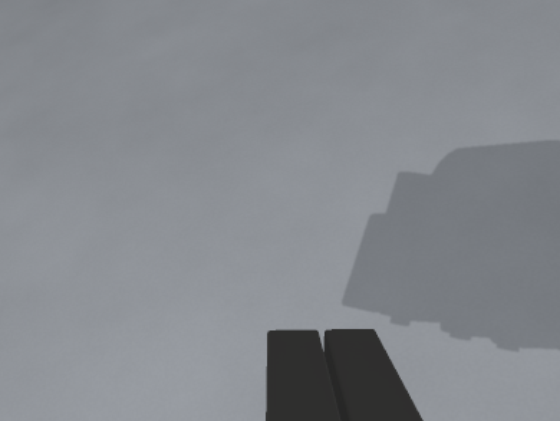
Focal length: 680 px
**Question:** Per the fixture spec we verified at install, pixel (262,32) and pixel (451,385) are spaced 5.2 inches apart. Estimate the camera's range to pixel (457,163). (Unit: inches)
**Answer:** 6.2

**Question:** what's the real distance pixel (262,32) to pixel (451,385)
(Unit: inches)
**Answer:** 5.2

